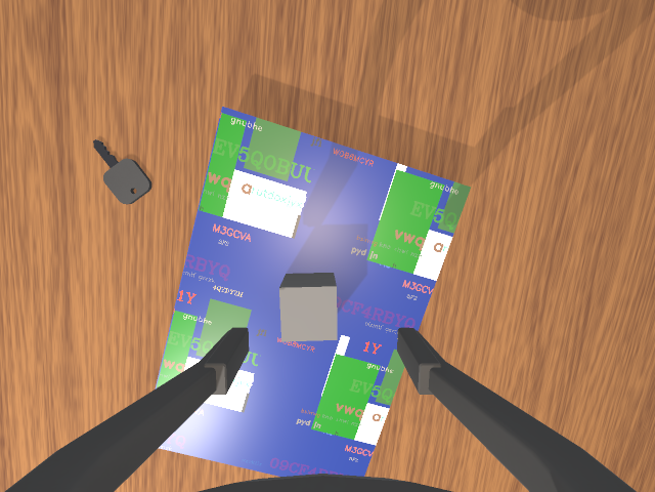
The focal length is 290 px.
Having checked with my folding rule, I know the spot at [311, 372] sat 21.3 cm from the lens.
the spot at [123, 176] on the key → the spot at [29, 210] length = 7.8 cm.
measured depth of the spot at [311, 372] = 21.3 cm.
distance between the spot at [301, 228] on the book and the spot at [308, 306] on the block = 5.5 cm.
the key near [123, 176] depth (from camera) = 21.1 cm.
